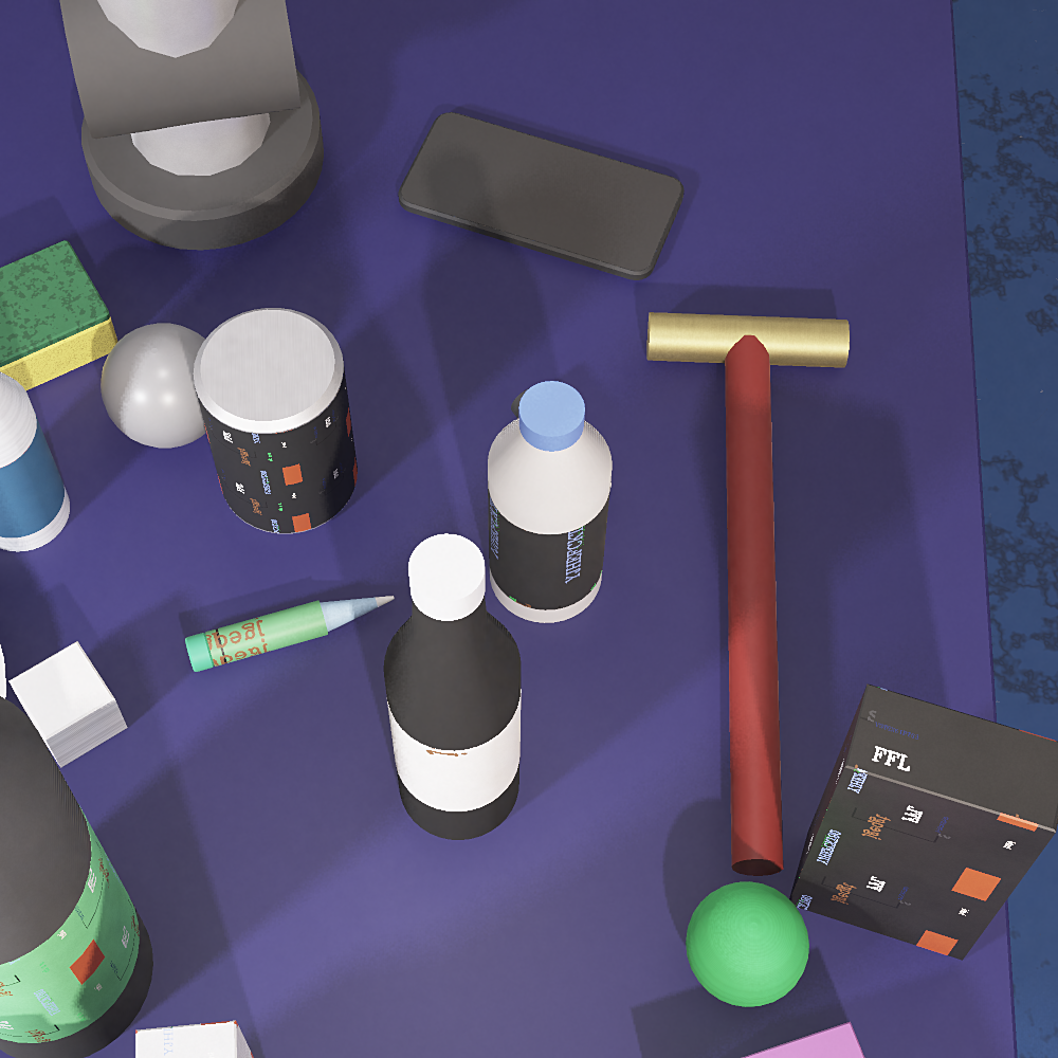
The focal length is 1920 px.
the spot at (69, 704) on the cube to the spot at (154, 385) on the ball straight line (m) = 0.17
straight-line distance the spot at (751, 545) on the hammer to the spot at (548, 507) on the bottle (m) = 0.14
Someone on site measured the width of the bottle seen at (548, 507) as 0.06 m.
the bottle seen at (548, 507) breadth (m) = 0.06
